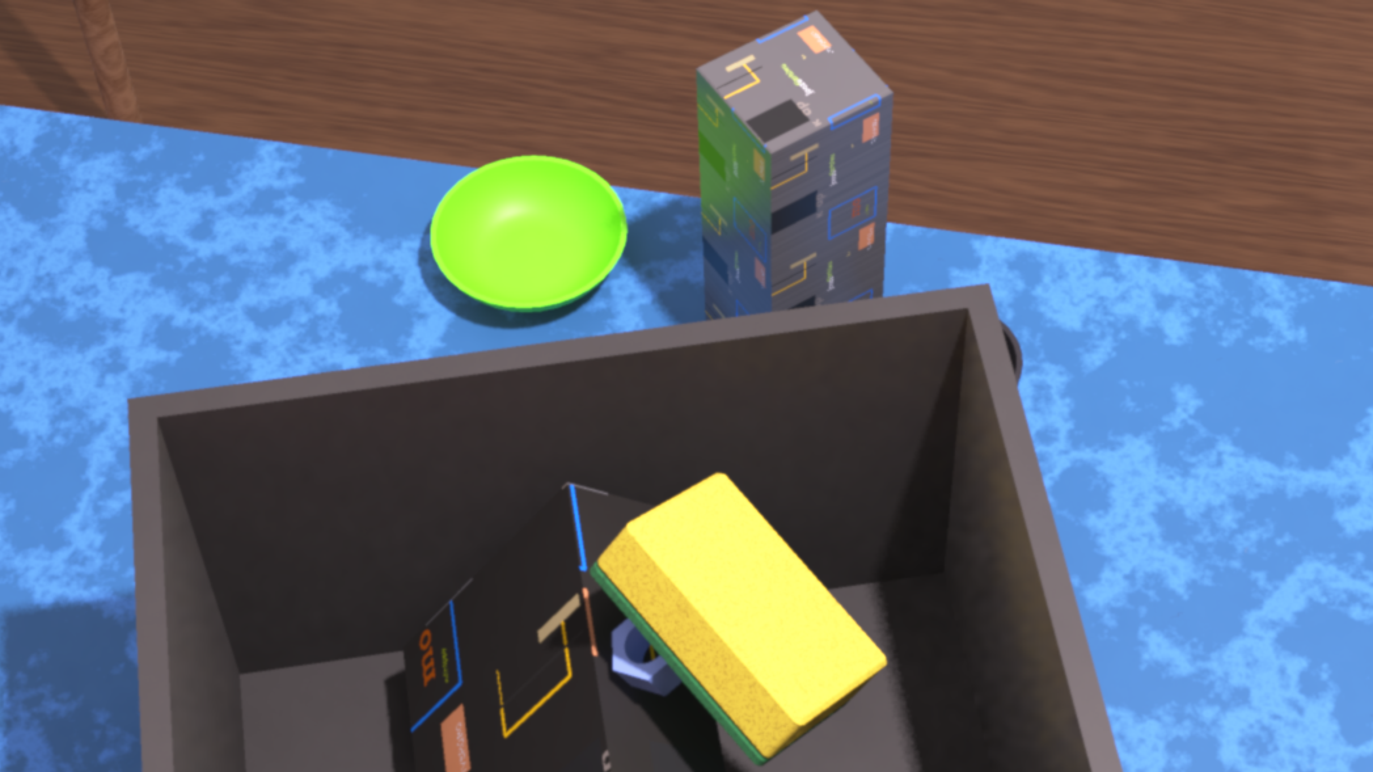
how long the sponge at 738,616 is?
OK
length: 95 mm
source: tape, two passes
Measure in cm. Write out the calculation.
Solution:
True size = 9.5 cm (your figure)
So the length is 9.5 cm.
